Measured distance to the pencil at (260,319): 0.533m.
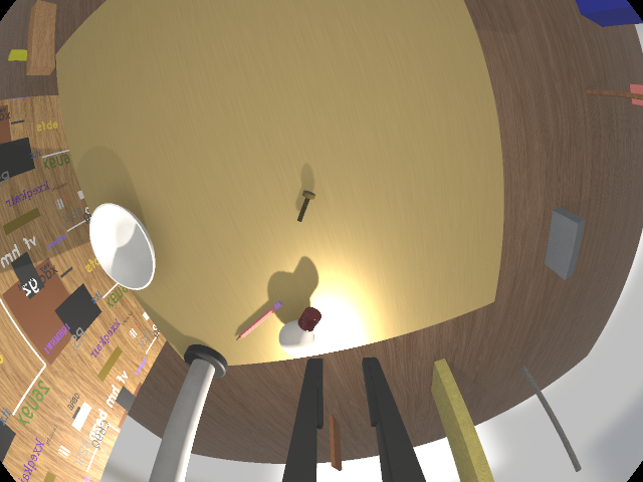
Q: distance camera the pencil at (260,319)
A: 0.533m
